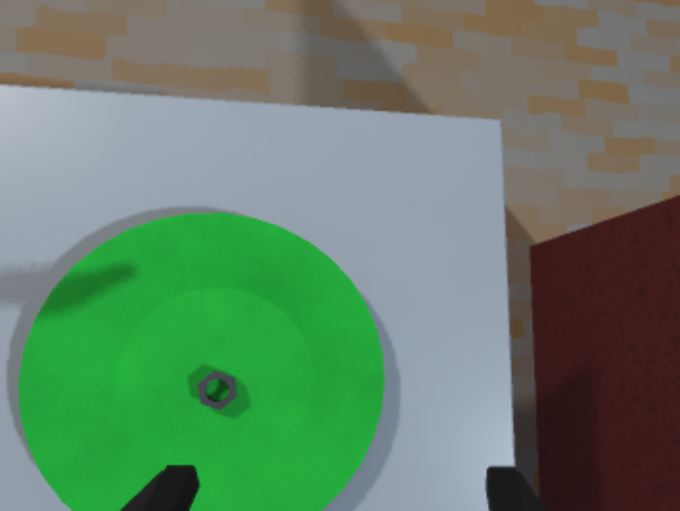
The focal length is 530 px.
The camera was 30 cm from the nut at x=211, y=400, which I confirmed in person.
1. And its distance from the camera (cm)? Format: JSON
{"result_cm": 30}
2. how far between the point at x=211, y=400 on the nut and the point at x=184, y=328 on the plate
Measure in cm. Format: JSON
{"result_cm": 4.4}
